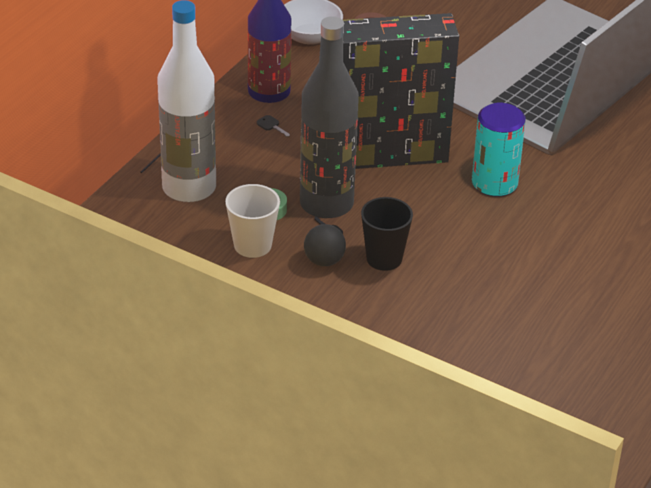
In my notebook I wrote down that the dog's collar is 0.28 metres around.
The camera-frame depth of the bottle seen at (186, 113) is 2.53 metres.
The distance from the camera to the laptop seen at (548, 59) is 2.89 metres.
